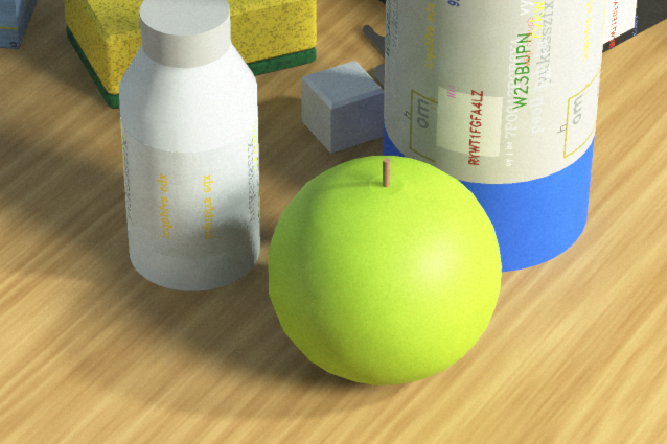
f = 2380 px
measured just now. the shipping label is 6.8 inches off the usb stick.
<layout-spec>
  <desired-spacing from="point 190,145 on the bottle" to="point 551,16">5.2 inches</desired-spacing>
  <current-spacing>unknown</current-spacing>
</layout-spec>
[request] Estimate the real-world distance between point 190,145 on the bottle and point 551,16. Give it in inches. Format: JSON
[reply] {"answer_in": 5}
